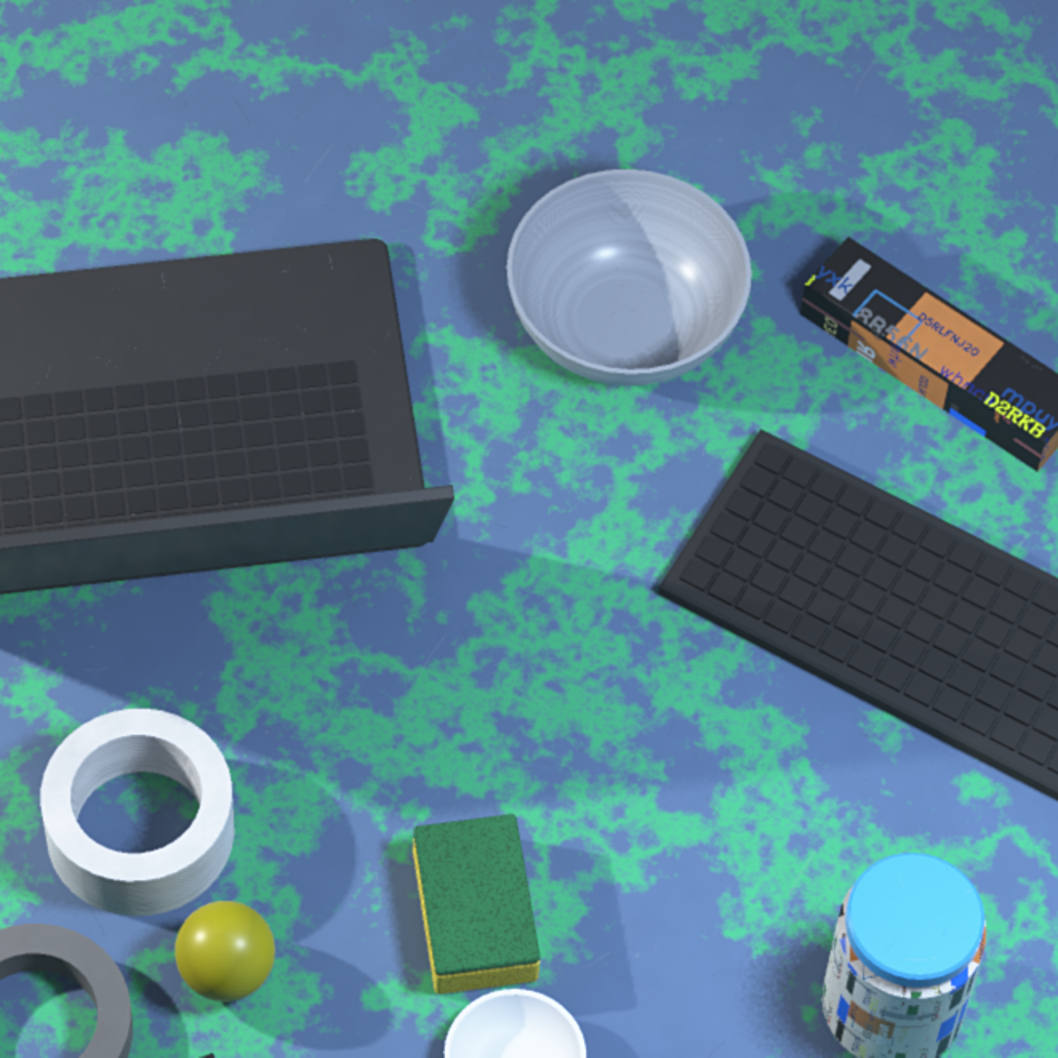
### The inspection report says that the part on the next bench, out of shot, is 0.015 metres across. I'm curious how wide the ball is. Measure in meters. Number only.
0.06

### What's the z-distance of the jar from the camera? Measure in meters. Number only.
2.25

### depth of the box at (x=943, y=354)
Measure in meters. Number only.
2.56

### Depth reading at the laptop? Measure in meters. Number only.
2.55

